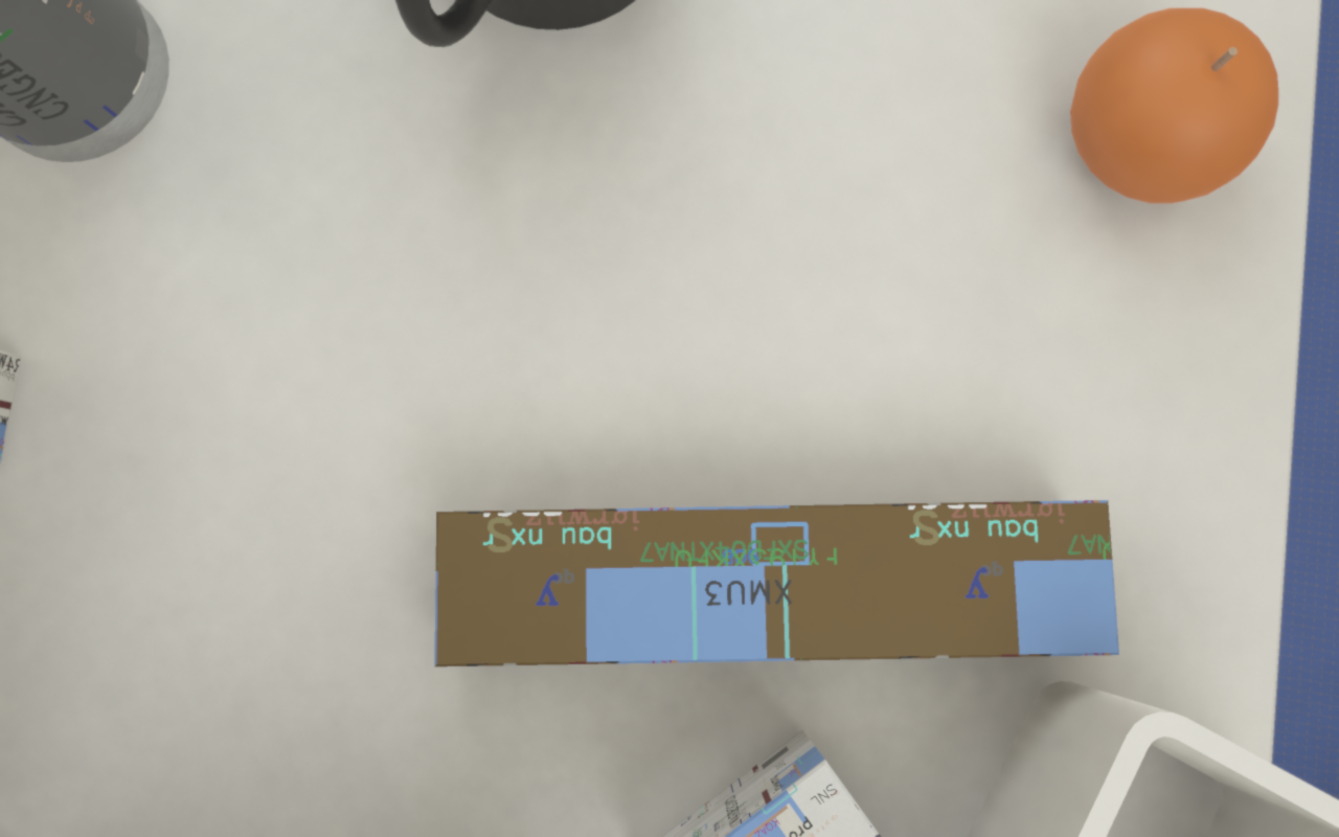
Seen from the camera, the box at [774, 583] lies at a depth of 31.6 centimeters.
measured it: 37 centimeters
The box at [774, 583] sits 37 centimeters from the camera.
